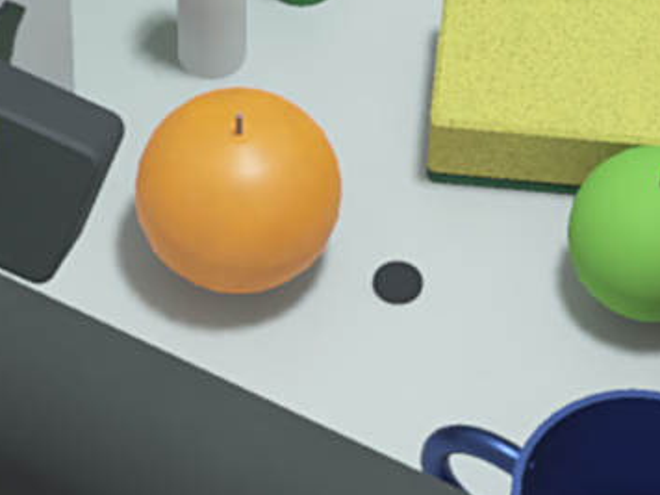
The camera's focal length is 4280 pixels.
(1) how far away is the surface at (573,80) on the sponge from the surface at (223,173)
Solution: That's roughly 14cm.
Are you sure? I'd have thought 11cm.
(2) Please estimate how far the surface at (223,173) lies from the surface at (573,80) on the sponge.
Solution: roughly 14cm
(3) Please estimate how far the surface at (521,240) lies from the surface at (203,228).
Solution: That's roughly 12.8cm.
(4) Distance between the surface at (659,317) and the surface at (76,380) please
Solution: It comes to 51.7cm.
